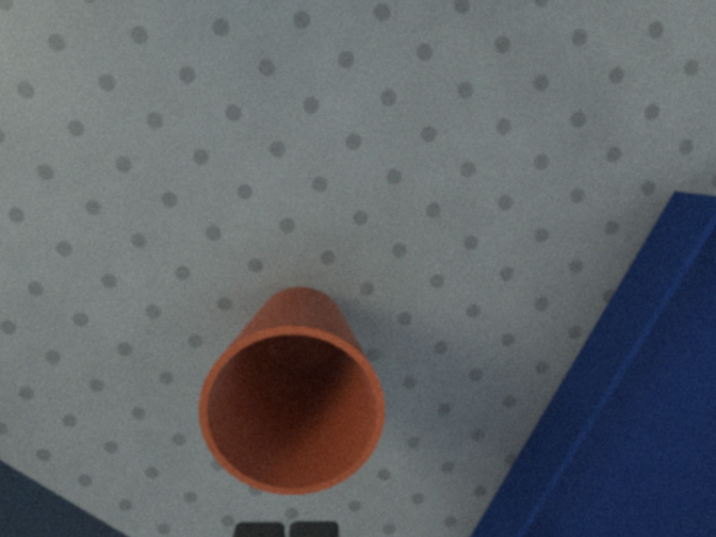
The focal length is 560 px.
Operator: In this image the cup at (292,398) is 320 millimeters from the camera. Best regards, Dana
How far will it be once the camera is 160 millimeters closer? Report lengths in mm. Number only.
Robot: 160
